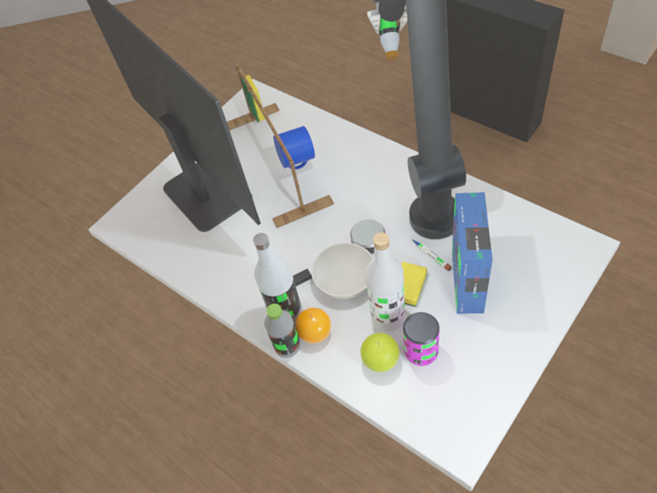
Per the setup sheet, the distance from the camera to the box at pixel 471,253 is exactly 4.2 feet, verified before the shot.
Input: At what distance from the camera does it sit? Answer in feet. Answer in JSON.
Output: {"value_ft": 4.2}
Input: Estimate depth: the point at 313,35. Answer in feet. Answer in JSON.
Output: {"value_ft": 11.8}
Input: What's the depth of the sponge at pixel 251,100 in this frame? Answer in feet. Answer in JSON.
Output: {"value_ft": 5.7}
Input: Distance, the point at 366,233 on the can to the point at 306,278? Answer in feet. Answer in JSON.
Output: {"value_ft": 0.6}
